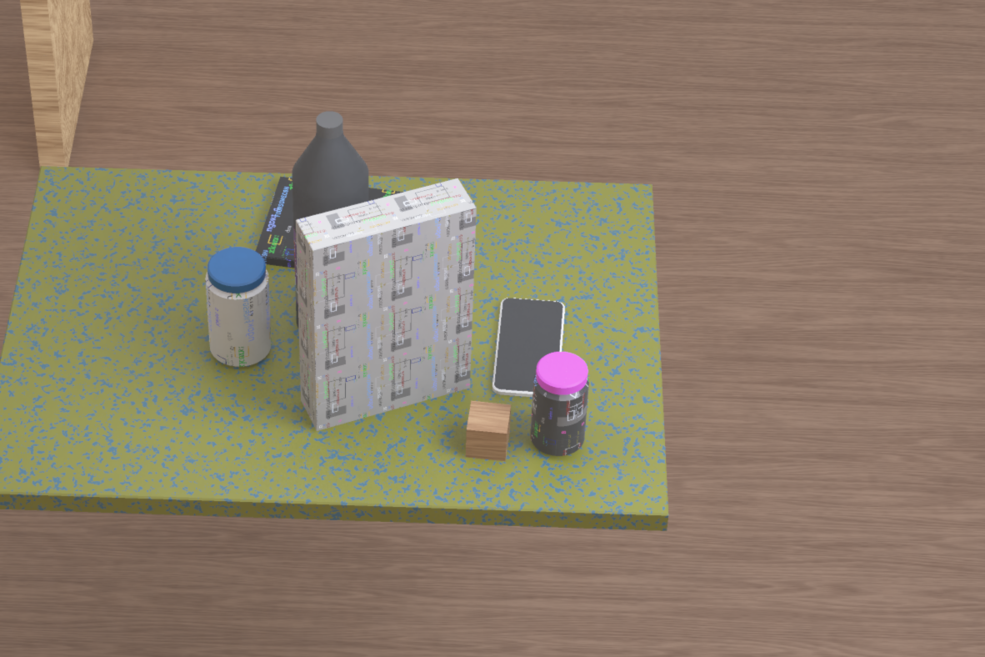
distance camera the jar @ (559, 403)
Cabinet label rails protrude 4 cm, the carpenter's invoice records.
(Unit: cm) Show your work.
Actual span ≈ 6.1 cm
Endpoints: (533, 402), (587, 405)
Span in the image = √((587 - 533)² + (405 - 402)²) = 54 px
Focal length ≈ 2580 px
Depth = focal length × actual span / span in the image = 2580 × 6.1 / 54 = 291.4 cm
